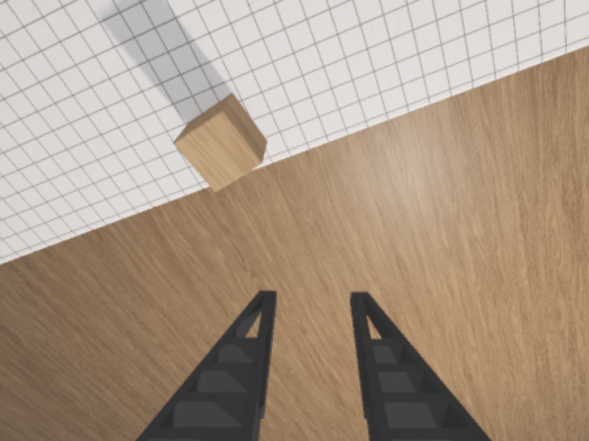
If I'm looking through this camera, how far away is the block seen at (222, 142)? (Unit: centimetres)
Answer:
24.9 cm
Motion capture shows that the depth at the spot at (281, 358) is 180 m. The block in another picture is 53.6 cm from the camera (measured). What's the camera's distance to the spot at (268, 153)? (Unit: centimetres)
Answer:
29.5 cm
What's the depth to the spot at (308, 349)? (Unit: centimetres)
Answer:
180.8 cm
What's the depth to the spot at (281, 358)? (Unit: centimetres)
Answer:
180 m can't be right. It looks like about 184.6 cm.
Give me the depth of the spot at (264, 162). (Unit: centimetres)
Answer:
29.9 cm
